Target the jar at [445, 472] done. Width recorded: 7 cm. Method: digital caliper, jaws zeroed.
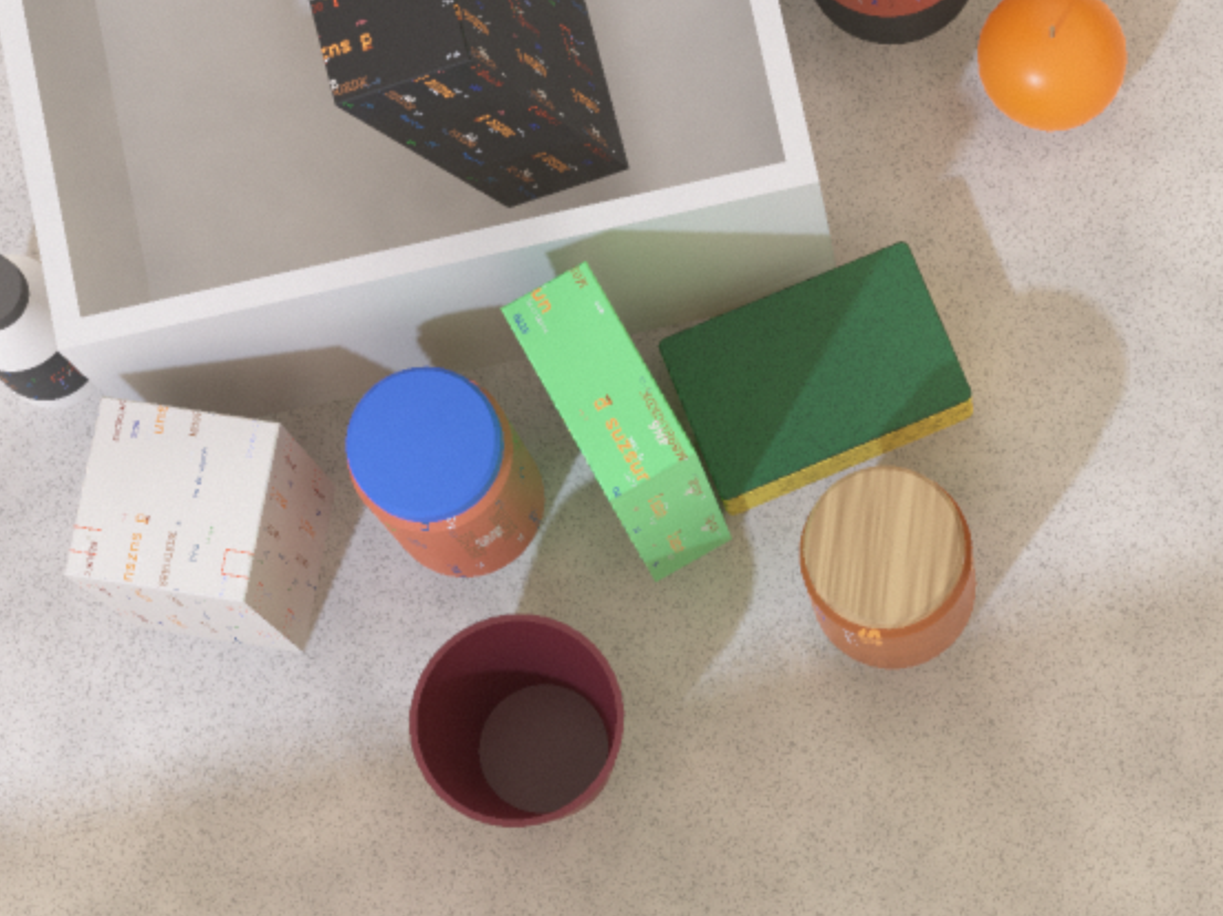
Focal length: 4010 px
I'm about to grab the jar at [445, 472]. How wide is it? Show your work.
Physical size: about 7.0 cm, as given
So the width is 7.0 cm.
